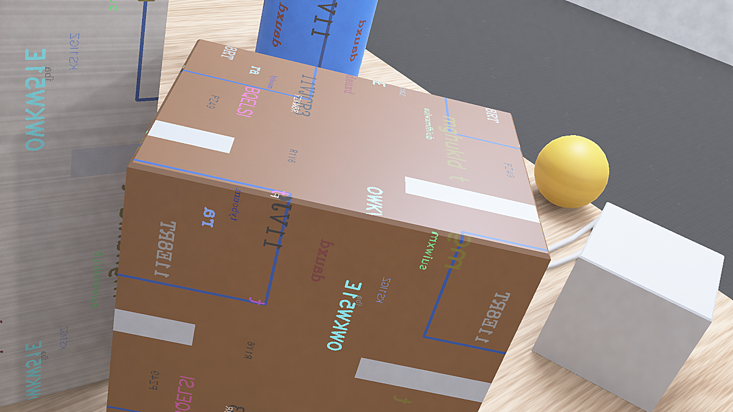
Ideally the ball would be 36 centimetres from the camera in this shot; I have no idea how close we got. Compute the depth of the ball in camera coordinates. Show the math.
Real size ≈ 4.0 cm
Edge pixels: (534, 171), (609, 171)
Apparent size = 609 - 534 = 75 px
Focal length ≈ 780 px
Distance from the camera = focal length × real size / apparent size = 780 × 4.0 / 75 = 41.6 cm
